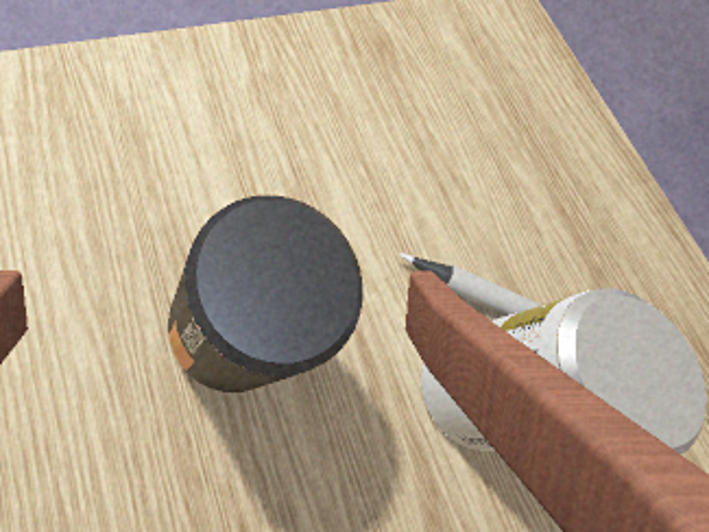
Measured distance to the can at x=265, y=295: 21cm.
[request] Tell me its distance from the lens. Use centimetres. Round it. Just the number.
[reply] 21
